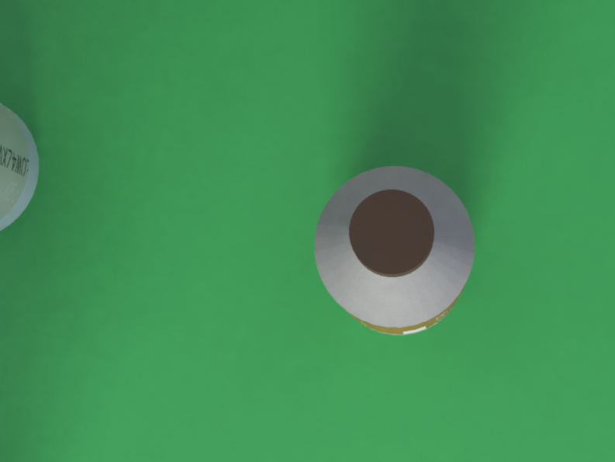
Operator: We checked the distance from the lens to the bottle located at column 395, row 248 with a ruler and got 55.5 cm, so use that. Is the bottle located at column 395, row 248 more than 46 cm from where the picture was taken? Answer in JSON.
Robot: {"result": true}
